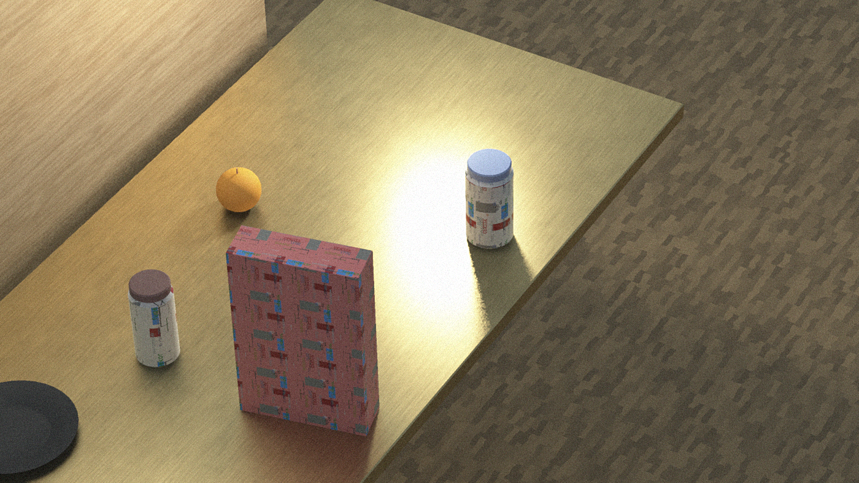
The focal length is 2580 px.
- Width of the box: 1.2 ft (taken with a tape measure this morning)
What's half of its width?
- 0.6 ft
